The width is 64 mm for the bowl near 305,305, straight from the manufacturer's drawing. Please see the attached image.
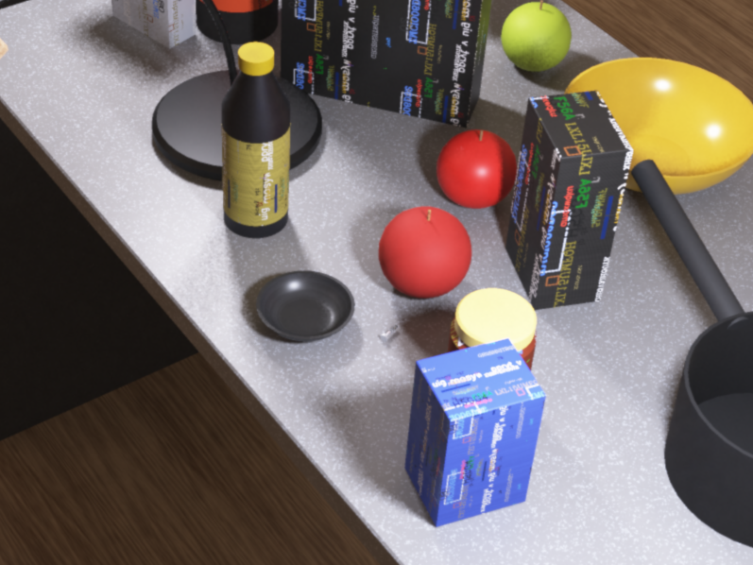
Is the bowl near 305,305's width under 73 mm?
Yep.
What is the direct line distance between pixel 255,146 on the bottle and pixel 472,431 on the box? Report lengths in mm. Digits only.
273
